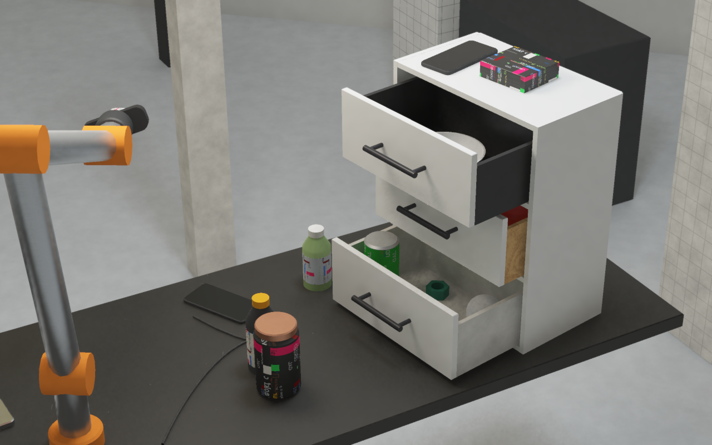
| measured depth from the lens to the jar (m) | 2.23 |
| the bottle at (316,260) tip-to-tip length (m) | 0.13 |
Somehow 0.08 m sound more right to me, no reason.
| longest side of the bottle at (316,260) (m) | 0.13 |
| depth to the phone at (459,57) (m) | 2.4 |
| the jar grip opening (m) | 0.08 |
